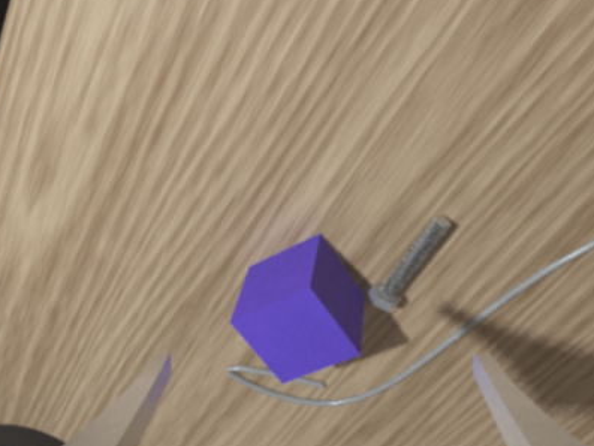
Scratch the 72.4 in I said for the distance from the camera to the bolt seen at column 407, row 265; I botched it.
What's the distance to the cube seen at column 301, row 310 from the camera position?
9.2 in
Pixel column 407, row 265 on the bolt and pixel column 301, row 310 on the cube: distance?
2 in
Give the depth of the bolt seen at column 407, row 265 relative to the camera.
9.9 in
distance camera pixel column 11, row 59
9.4 in
